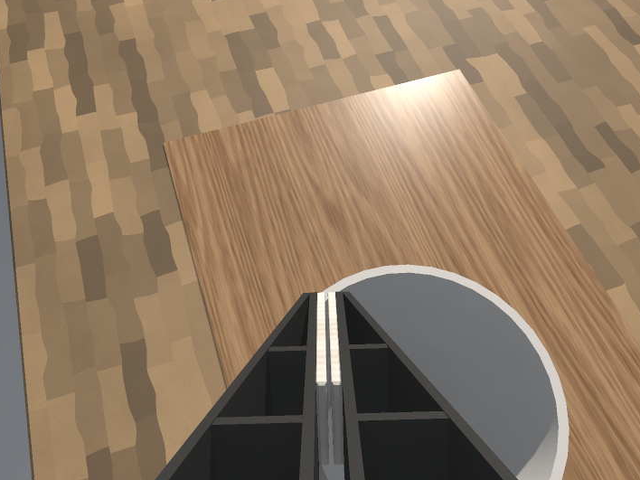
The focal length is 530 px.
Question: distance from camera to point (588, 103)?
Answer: About 34.8 centimeters.

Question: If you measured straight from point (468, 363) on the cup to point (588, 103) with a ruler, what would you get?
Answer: About 23.6 centimeters.

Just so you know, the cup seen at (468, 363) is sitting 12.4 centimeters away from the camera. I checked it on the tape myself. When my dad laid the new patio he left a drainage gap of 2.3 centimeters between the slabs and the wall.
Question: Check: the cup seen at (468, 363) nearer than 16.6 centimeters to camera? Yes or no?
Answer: Yes.

